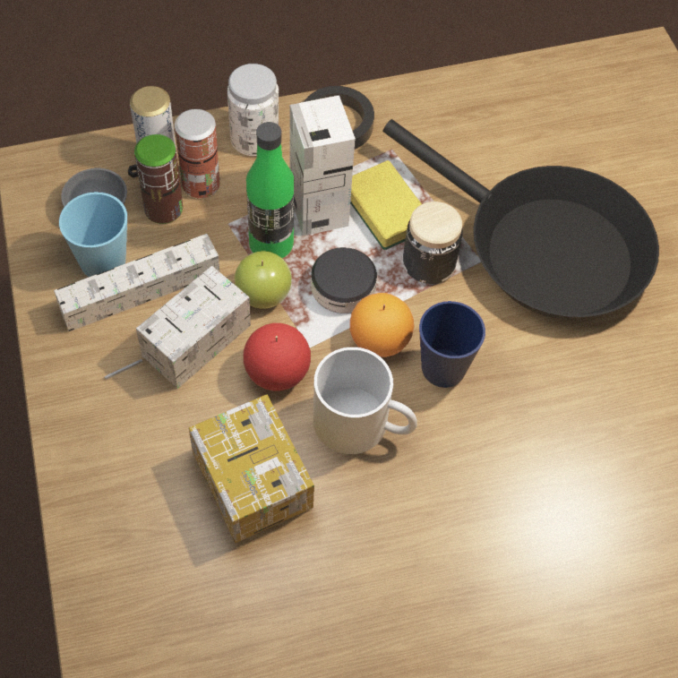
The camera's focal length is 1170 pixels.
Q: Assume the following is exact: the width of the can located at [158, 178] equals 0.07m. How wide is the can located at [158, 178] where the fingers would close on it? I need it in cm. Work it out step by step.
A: Physical size ≈ 7.0 cm (from the question)
So the width is 7.0 cm.
